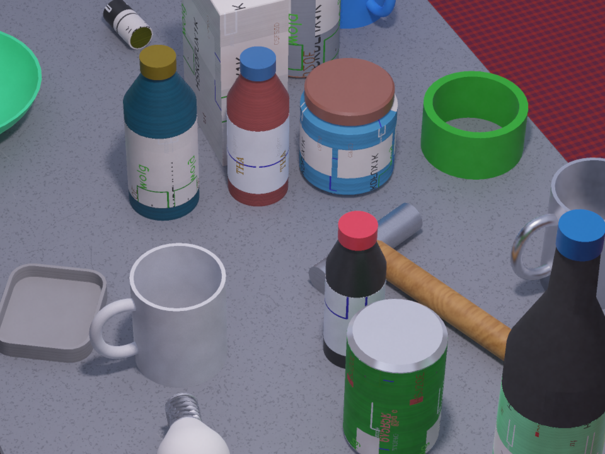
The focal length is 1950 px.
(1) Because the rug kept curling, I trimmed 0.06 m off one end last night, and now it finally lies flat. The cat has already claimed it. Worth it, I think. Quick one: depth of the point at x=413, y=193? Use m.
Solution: It's about 1.7 m away.
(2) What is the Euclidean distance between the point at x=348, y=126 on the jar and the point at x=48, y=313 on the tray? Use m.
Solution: ~0.29 m
